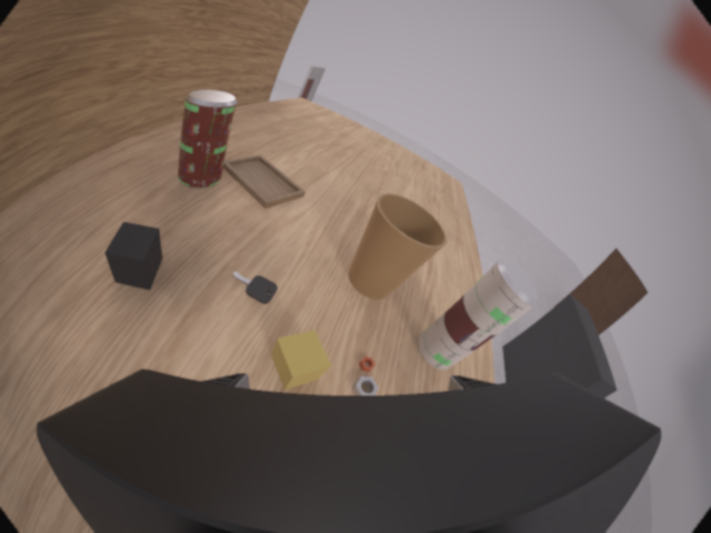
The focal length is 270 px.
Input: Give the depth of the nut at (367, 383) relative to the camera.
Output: 8.9 inches
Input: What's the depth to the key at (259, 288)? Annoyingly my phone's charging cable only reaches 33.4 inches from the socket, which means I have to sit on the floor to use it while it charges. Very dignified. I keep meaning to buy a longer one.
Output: 9.7 inches
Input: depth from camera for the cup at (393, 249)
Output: 9.6 inches
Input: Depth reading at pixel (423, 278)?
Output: 14.9 inches
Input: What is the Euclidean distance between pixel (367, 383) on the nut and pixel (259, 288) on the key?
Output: 5.3 inches
